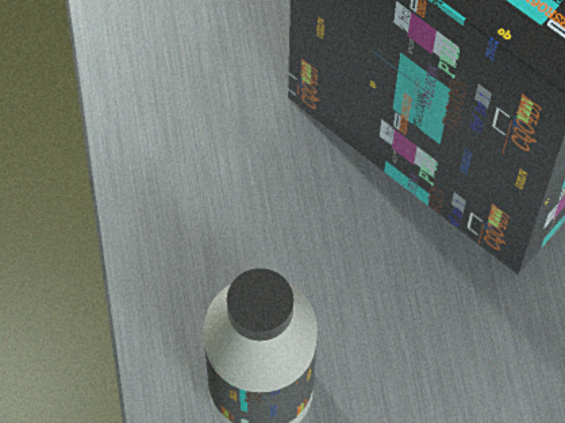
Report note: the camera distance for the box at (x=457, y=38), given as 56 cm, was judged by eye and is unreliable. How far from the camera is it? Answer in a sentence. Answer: The camera is separated from the box at (x=457, y=38) by 85.2 cm.
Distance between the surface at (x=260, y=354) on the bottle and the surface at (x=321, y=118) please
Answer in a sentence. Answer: The distance from the surface at (x=260, y=354) on the bottle to the surface at (x=321, y=118) is 19.7 cm.
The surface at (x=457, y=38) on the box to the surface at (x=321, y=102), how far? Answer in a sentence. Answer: A straight line from the surface at (x=457, y=38) on the box to the surface at (x=321, y=102) would be 17.9 cm long.
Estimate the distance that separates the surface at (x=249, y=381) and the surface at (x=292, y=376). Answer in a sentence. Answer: The Euclidean distance from the surface at (x=249, y=381) to the surface at (x=292, y=376) measures 2.1 cm.
